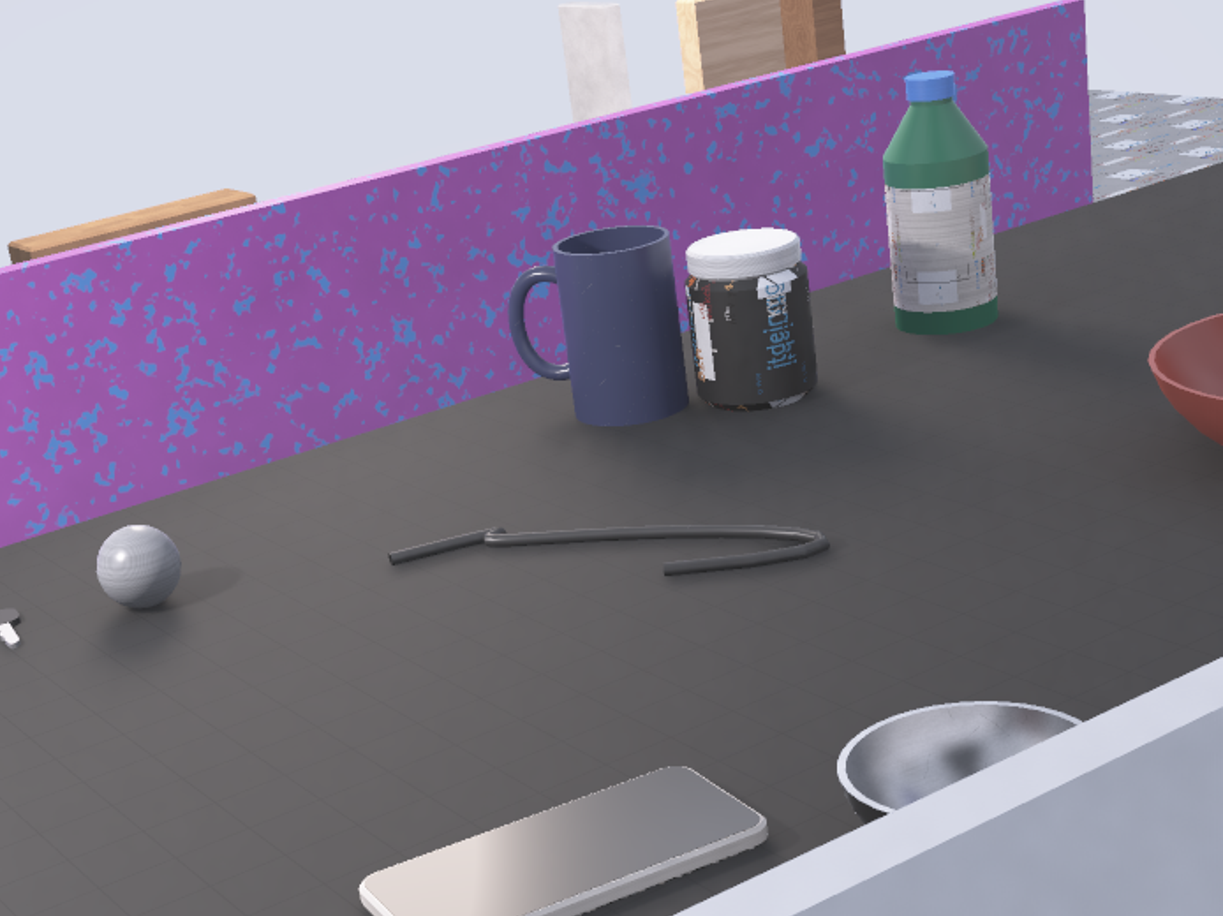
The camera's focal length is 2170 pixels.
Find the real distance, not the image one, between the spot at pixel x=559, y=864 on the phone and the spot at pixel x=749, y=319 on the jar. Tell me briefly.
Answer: Roughly 55.1 cm.
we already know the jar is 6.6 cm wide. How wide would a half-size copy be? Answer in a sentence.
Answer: It works out to 3.3 cm.
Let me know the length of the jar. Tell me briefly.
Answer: 9.7 cm.
